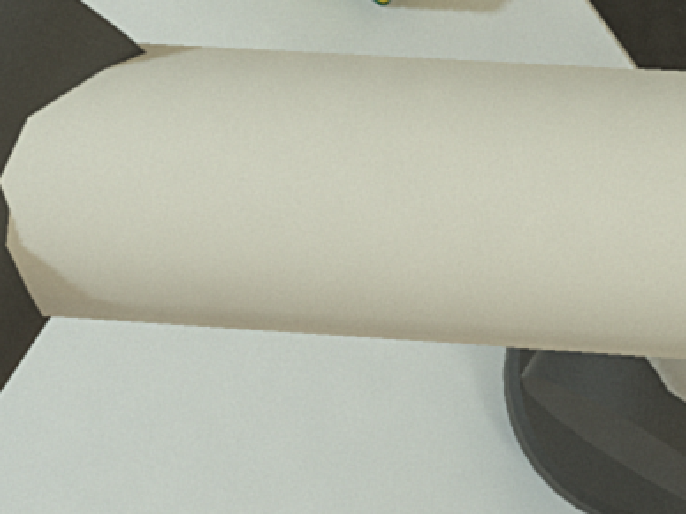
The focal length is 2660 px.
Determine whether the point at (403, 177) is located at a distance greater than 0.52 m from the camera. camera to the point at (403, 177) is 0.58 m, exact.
yes
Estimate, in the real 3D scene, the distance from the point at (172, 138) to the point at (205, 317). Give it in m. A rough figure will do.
approx. 0.04 m
